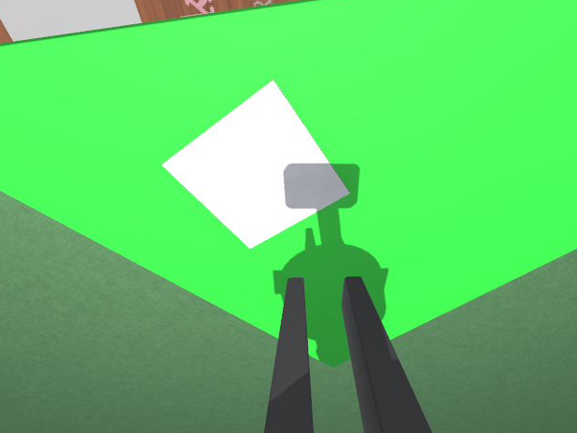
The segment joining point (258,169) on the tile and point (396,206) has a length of 10.4 cm.
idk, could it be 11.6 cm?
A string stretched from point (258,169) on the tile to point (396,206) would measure 10.4 cm.
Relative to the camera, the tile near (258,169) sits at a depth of 19.7 cm.
